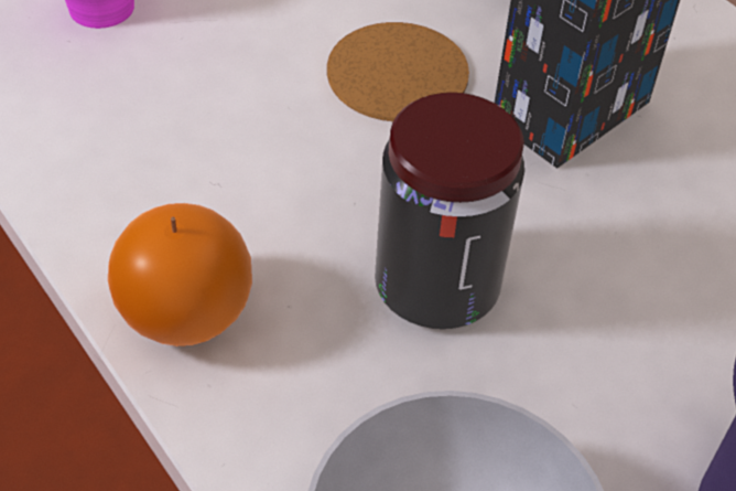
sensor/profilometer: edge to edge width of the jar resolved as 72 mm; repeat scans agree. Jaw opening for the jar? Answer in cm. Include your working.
True size = 7.2 cm (given)
There's nothing to calculate: the width is 7.2 cm.
